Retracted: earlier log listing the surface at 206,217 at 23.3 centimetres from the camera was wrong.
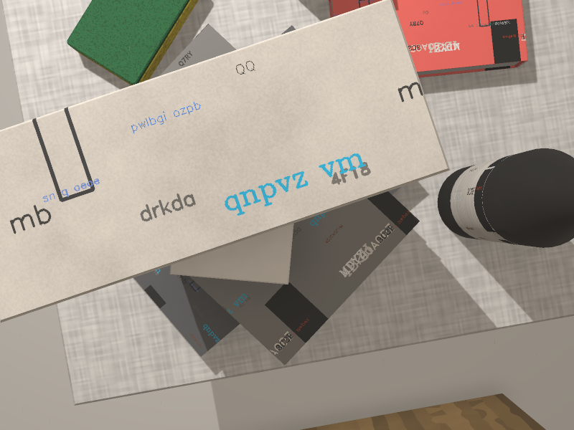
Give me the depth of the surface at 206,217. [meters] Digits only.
0.196

